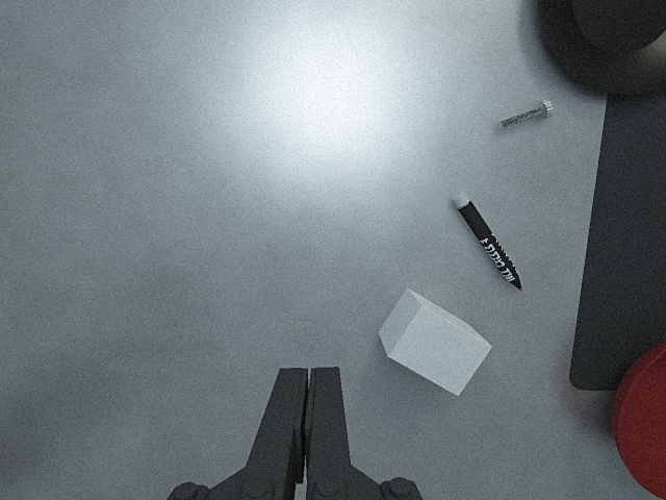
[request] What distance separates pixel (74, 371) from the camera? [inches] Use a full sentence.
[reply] In camera coordinates, pixel (74, 371) has a depth of 13.6 inches.
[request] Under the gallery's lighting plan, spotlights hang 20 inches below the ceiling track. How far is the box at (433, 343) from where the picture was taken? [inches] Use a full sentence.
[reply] Relative to the camera, the box at (433, 343) sits at a depth of 11.7 inches.
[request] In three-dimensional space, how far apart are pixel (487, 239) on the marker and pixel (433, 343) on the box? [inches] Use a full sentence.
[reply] Measured in 3D, the distance from pixel (487, 239) on the marker to pixel (433, 343) on the box is 3.9 inches.
